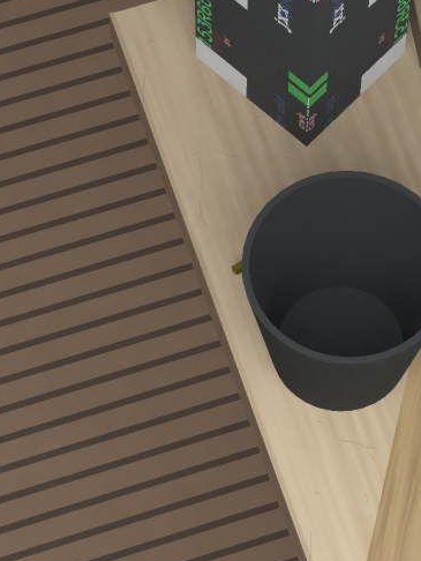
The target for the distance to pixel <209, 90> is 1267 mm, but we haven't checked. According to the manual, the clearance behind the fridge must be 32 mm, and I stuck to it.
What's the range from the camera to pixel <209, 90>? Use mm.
1113 mm.
